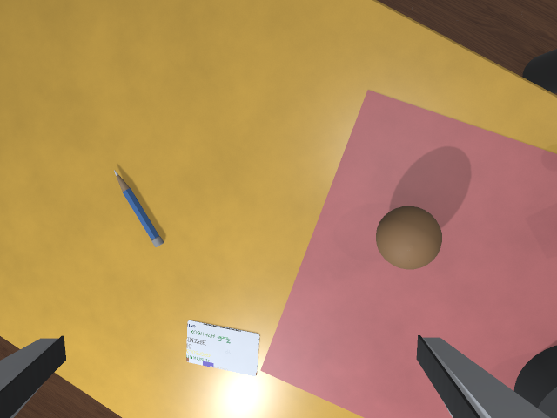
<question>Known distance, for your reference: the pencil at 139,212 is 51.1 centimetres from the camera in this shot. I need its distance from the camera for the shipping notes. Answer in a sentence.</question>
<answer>The pencil at 139,212 sits 51.1 centimetres from the camera.</answer>
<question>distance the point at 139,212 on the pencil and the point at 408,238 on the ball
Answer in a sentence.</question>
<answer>The 3D distance between the point at 139,212 on the pencil and the point at 408,238 on the ball comes to 32.3 centimetres.</answer>
